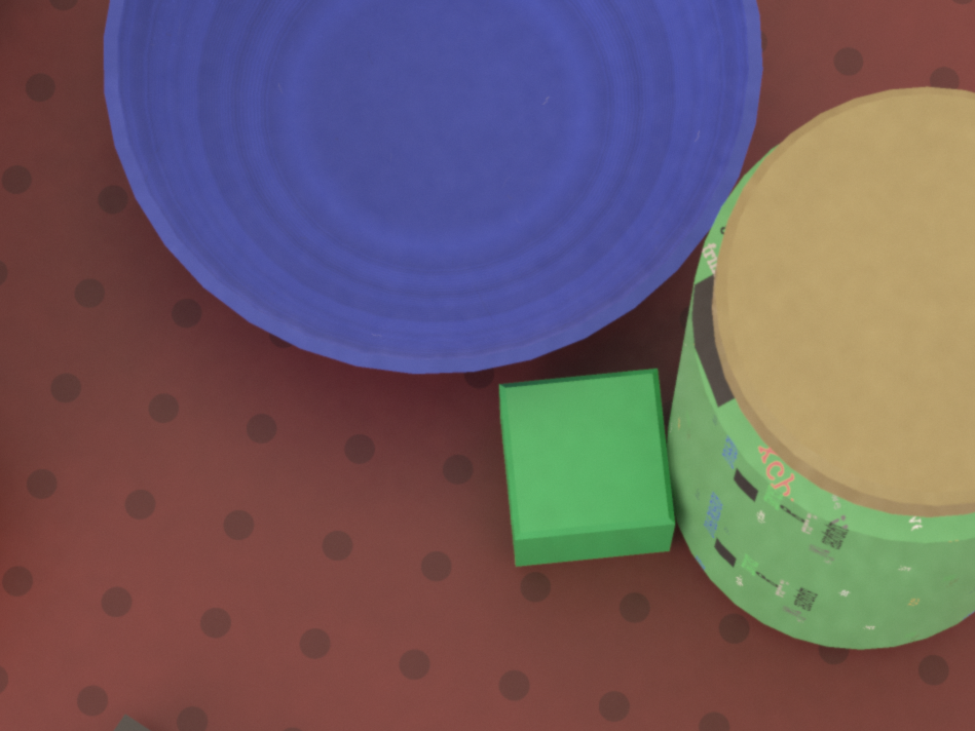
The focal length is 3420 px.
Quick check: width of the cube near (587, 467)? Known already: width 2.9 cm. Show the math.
True size = 2.9 cm, as given
So the width is 2.9 cm.
